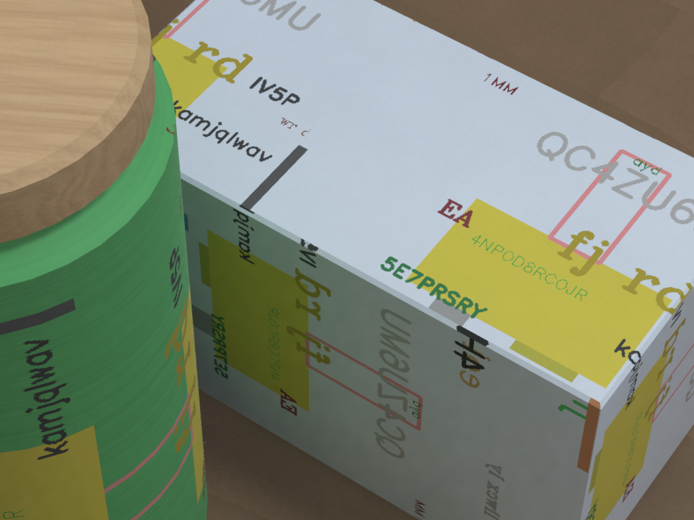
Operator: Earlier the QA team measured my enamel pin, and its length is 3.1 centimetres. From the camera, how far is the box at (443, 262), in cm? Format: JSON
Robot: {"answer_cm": 38.5}
